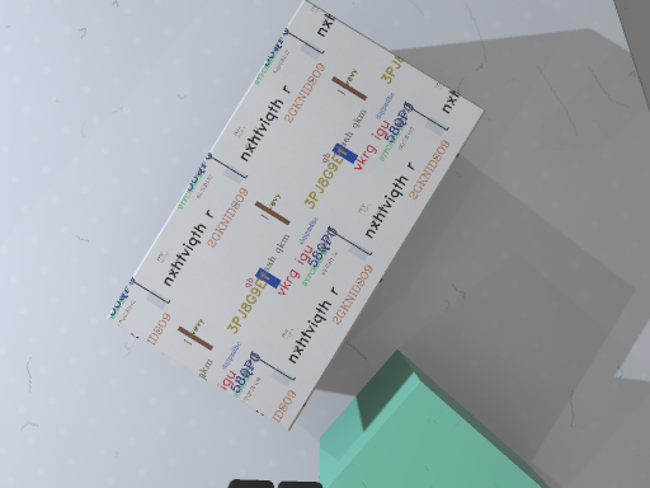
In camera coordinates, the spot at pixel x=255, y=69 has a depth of 25.5cm.
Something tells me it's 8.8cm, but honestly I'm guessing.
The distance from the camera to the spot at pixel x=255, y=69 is 25.5cm.
